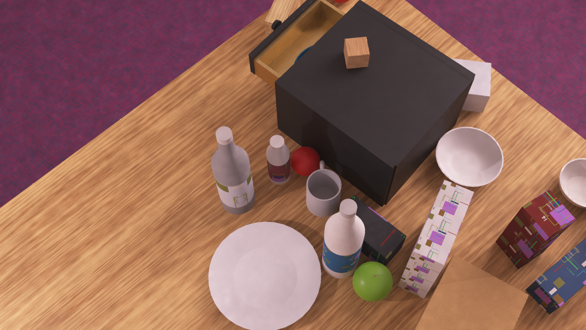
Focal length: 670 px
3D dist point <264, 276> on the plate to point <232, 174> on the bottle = 0.25m.
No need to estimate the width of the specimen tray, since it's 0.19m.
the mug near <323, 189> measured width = 0.08m.
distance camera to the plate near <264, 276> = 1.4m.
